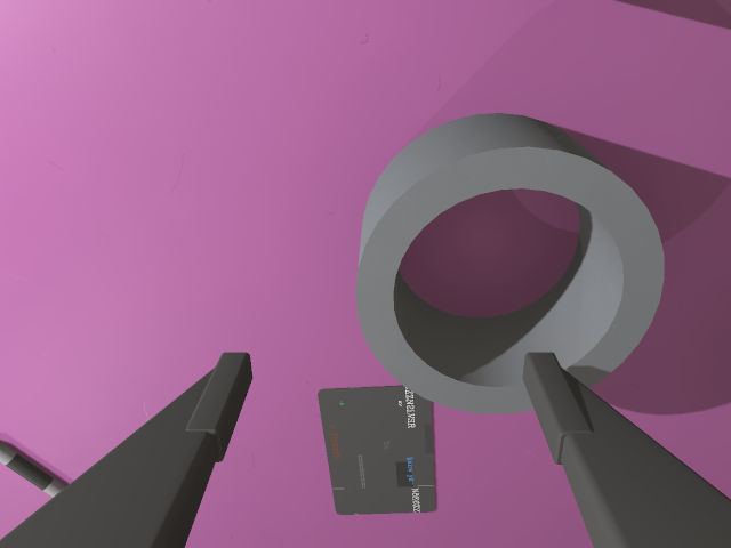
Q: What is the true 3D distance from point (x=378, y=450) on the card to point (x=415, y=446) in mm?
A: 19
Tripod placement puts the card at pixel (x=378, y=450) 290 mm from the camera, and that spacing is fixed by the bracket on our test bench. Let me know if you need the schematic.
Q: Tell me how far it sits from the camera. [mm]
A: 290
